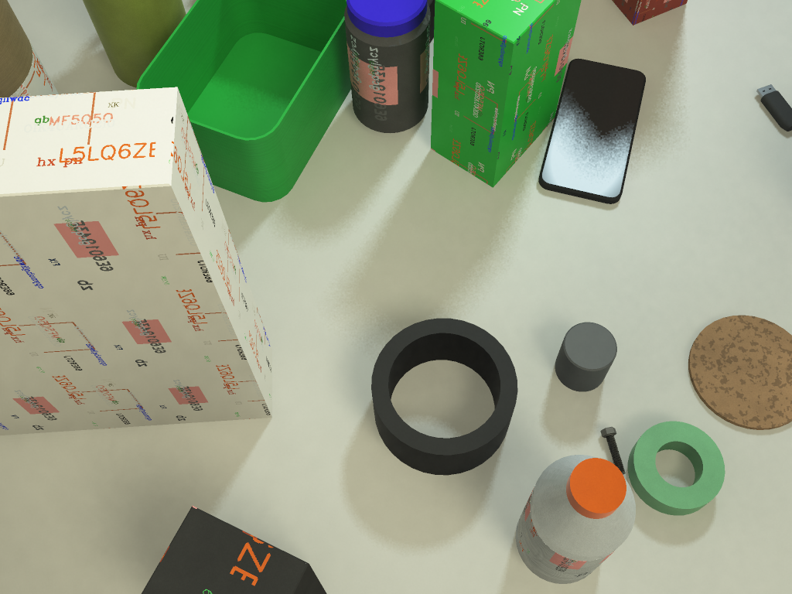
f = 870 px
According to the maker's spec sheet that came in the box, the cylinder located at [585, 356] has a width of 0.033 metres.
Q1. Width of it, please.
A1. 0.033 metres

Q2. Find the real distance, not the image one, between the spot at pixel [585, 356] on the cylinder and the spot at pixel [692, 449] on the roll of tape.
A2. About 0.089 metres

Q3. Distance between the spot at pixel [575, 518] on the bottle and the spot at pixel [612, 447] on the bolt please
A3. About 0.133 metres

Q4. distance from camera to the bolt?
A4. About 0.564 metres

